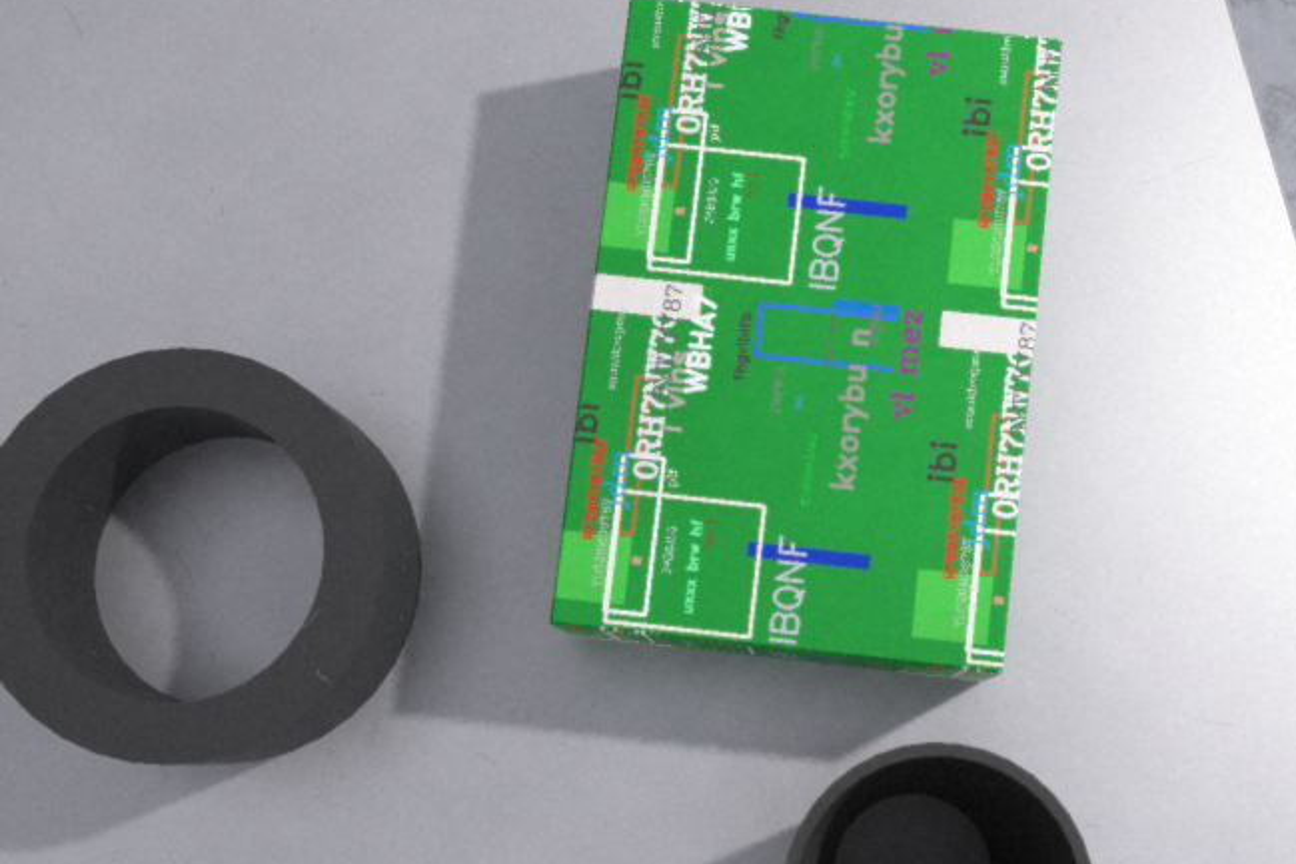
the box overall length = 0.169 meters
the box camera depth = 0.485 meters
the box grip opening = 0.114 meters
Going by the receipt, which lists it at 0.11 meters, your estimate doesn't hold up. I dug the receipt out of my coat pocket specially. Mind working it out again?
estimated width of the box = 0.11 meters
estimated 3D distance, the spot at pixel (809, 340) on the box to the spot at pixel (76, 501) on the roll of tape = 0.193 meters
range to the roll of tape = 0.485 meters
